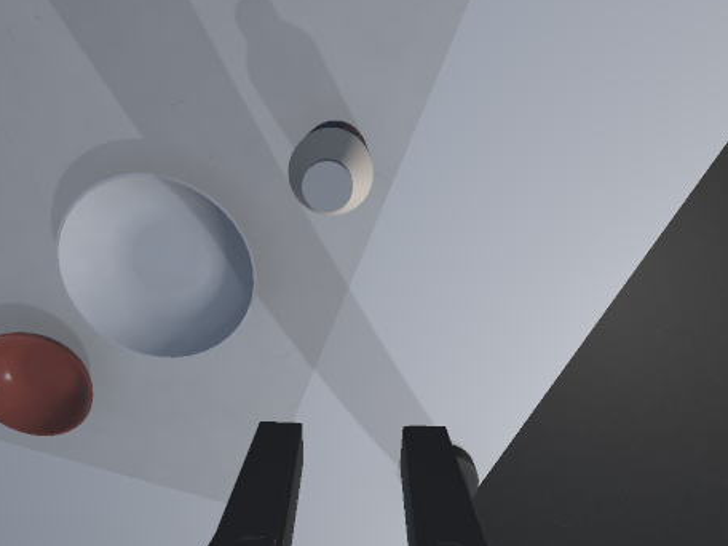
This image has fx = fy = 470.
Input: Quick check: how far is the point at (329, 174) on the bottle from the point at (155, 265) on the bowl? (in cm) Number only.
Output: 26.7
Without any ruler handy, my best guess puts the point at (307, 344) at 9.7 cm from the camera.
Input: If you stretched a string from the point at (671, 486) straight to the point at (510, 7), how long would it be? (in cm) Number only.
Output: 157
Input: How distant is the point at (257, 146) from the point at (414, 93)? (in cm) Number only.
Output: 14.6
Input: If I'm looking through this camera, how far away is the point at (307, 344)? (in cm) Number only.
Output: 49.9
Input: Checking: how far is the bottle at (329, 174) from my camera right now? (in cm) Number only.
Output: 27.5
